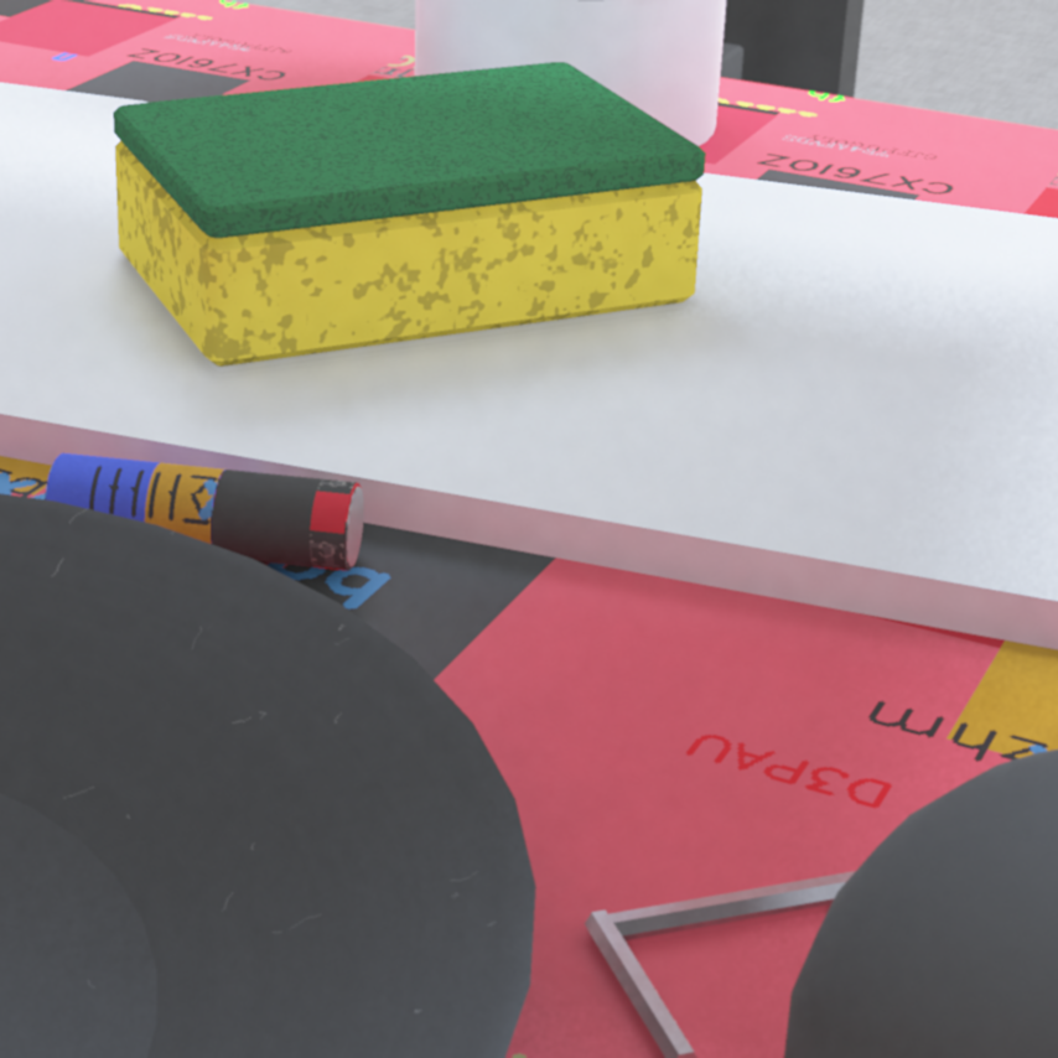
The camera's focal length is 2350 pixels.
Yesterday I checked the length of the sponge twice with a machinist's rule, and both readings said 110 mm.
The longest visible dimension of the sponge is 110 mm.
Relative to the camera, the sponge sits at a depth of 409 mm.
